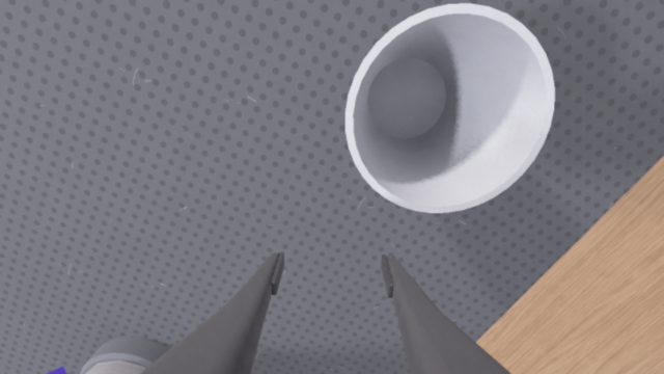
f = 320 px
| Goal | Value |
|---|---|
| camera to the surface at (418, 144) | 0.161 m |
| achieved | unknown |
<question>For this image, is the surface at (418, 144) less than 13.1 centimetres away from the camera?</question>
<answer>Nope</answer>
